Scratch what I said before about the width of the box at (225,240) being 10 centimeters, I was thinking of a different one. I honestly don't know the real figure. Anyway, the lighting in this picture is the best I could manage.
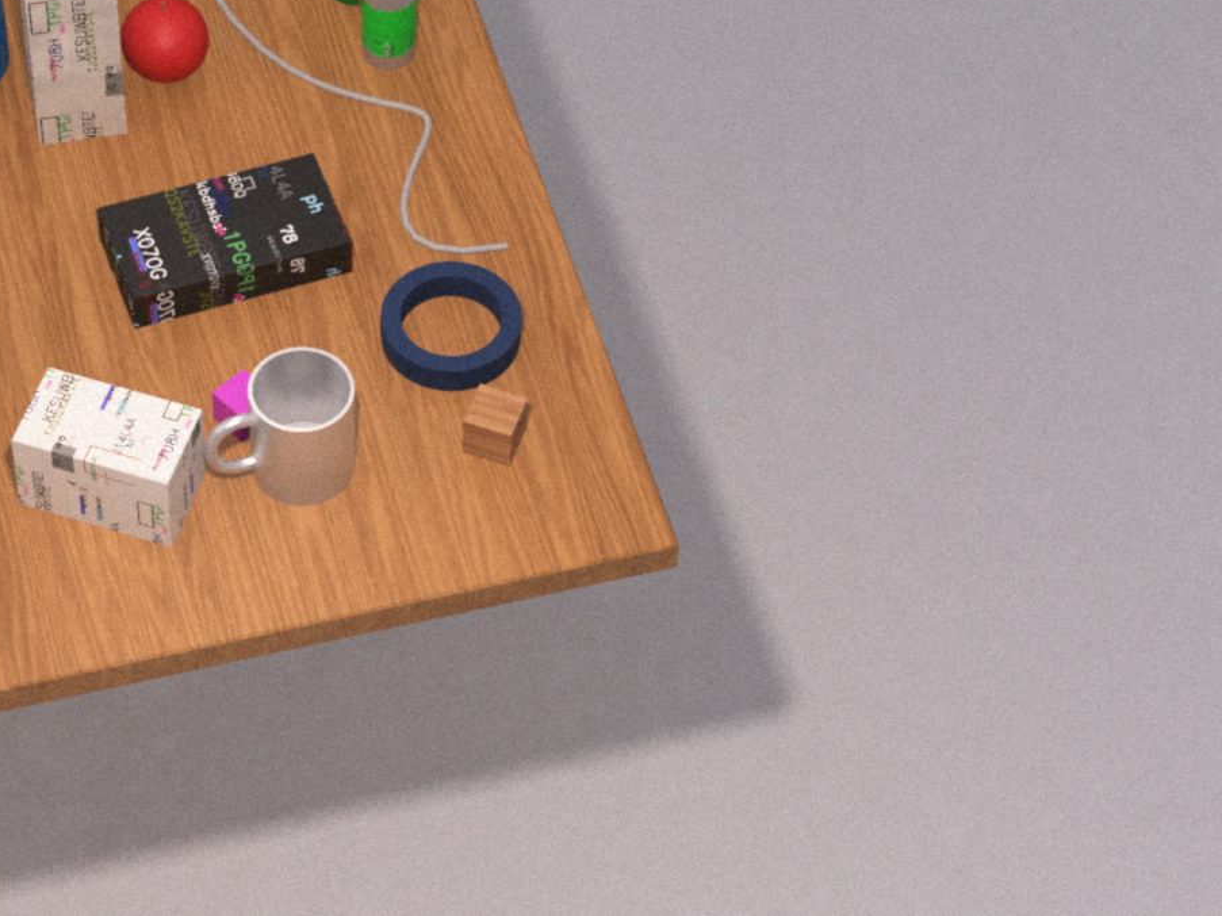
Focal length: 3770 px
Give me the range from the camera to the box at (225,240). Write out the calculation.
True size ≈ 10.0 cm
Opposite edges: (209, 179), (241, 300)
Apparent size = √((241 - 209)² + (300 - 179)²) = 125 px
Depth = focal length × true size / apparent size = 3770 × 10.0 / 125 = 301.6 cm
